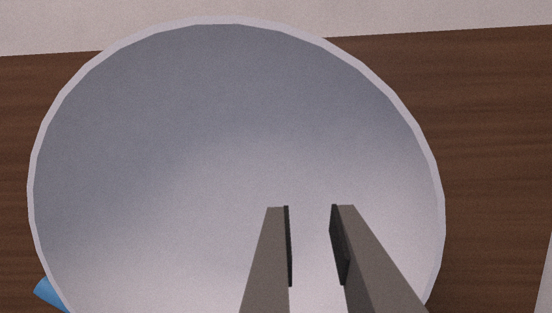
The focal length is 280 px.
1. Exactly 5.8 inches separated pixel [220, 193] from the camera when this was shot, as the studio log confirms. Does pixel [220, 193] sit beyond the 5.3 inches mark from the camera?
yes
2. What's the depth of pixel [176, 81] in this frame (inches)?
4.8 inches
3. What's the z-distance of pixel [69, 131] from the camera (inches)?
4.6 inches
